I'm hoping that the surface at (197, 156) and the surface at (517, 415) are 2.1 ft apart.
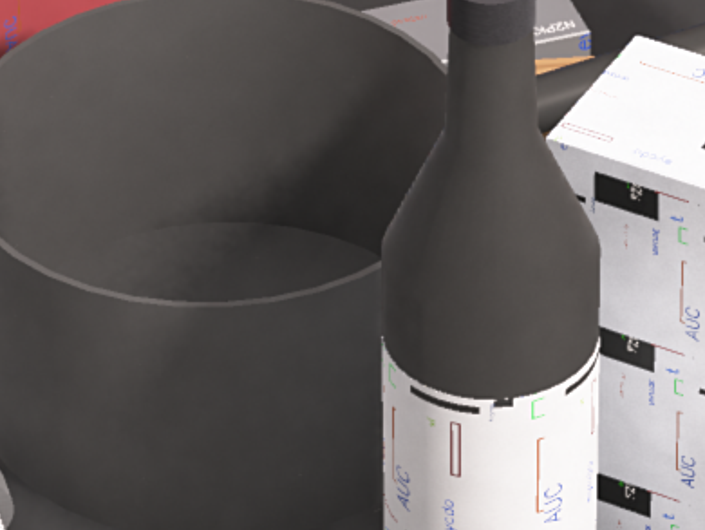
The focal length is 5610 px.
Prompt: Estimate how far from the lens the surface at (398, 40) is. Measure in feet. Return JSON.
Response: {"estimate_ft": 7.1}

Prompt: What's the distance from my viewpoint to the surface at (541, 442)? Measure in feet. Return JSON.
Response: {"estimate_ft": 6.4}

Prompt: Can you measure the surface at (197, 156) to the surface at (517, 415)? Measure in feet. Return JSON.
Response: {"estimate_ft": 1.1}

